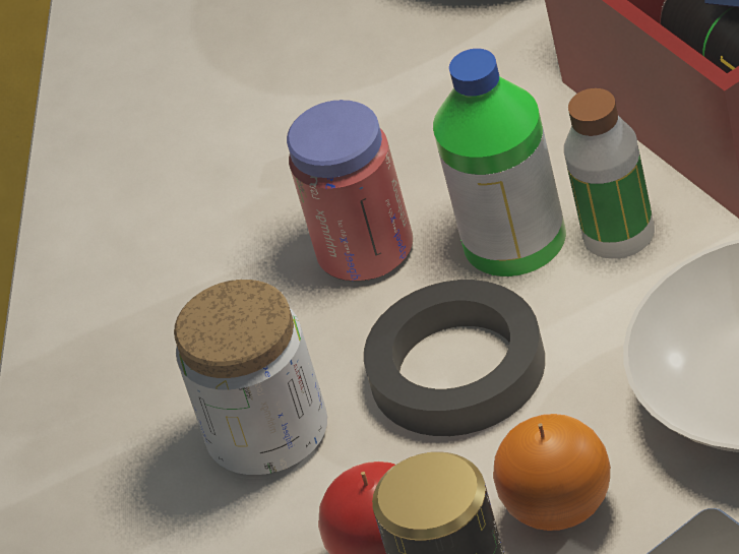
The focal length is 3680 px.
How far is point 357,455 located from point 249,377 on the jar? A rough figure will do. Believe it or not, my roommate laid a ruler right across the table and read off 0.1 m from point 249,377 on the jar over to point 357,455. I get 0.1 m.
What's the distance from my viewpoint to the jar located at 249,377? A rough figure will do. The depth is 2.2 m.
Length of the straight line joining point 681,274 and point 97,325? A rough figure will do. It comes to 0.4 m.
